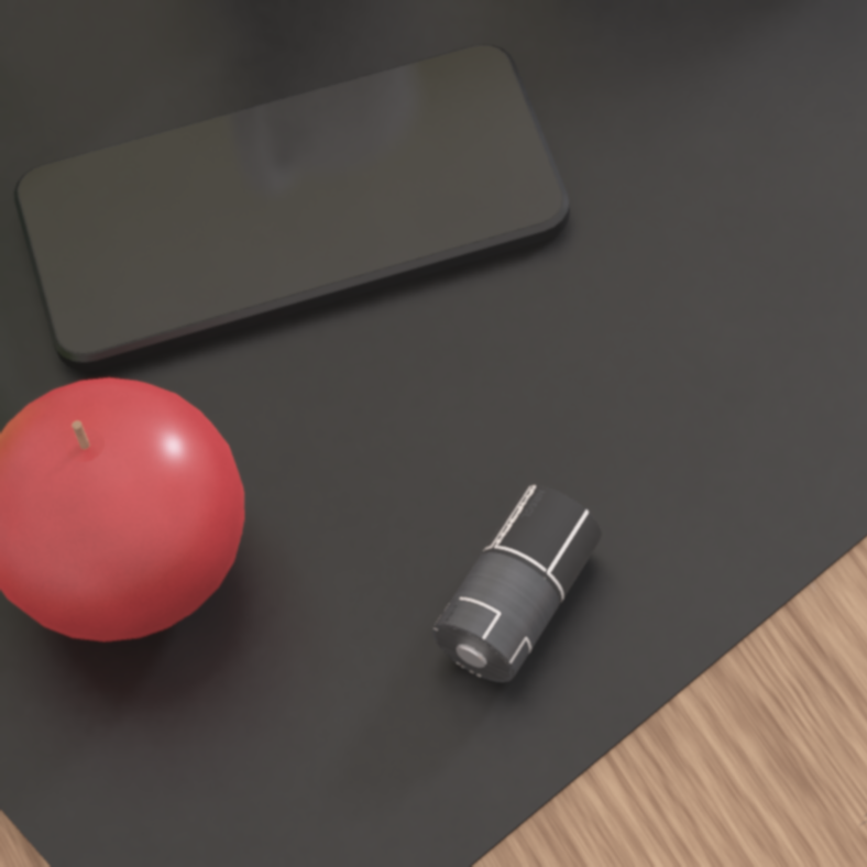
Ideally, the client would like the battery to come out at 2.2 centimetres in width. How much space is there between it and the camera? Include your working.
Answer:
Real size ≈ 2.5 cm
Edges: (479, 558), (557, 608)
Size in the image = √((557 - 479)² + (608 - 558)²) = 93 px
Focal length ≈ 2880 px
Depth = focal length × real size / size in the image = 2880 × 2.5 / 93 = 77.4 cm
